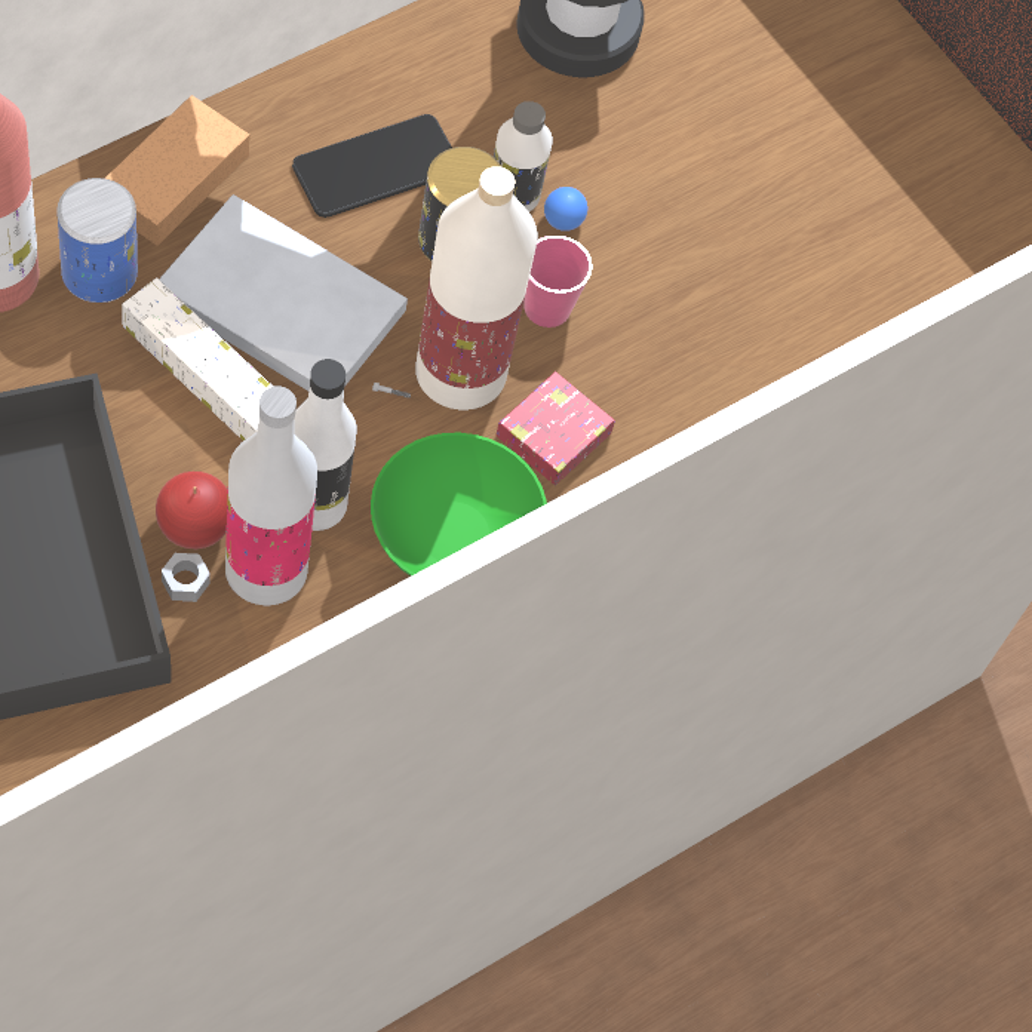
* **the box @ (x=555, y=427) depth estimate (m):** 2.38
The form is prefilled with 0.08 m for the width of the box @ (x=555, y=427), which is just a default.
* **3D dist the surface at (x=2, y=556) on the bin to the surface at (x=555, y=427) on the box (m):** 0.53
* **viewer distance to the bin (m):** 2.33
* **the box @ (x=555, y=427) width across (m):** 0.09
